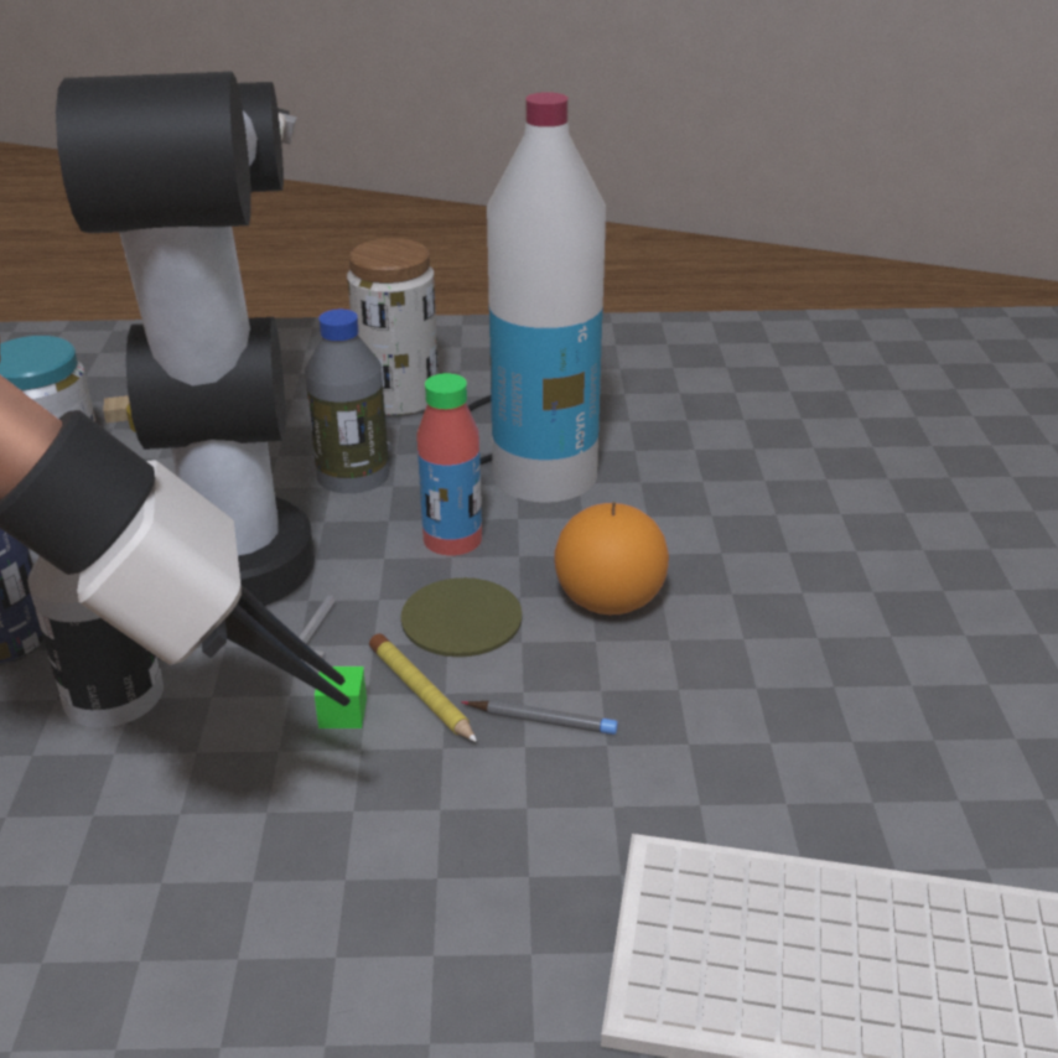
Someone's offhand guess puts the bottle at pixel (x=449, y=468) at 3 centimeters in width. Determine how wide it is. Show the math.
Depth ≈ 92.8 cm
Endpoints: (419, 465), (479, 463)
Apparent size = √((479 − 419)² + (465 − 463)²) = 60 px
Focal length ≈ 1260 px
Real size = depth × apparent size / focal length = 92.8 × 60 / 1260 = 4.4 cm
